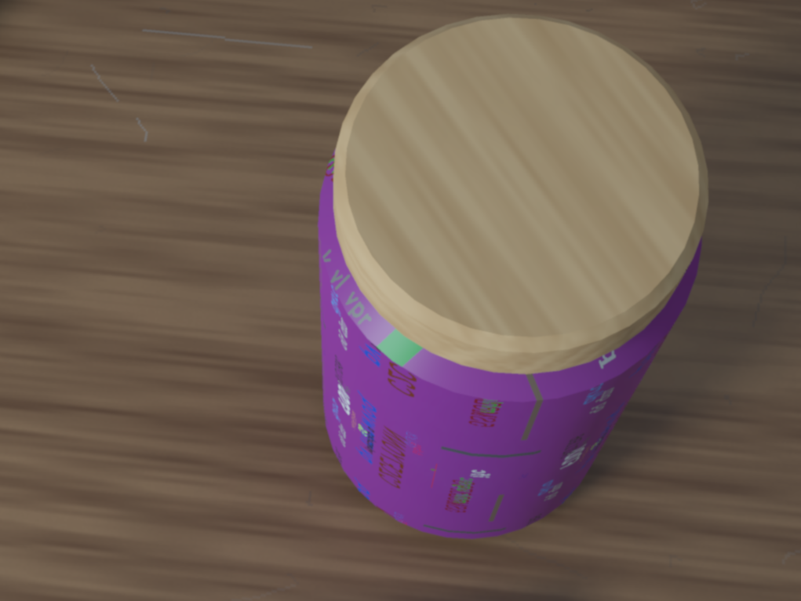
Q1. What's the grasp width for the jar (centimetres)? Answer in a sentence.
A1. It measures about 6.5 centimetres.

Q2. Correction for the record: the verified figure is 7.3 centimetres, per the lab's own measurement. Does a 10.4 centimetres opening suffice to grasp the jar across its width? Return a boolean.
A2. True

